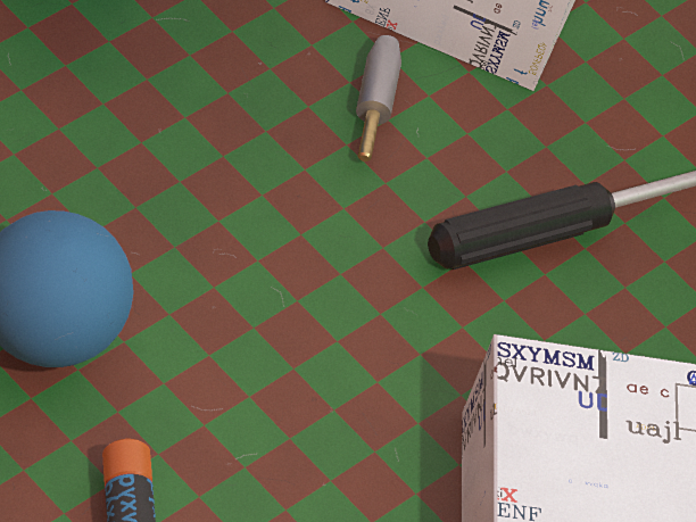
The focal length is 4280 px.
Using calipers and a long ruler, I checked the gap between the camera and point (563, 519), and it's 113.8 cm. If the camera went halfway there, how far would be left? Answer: 56.9 cm
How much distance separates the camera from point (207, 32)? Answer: 126.7 cm
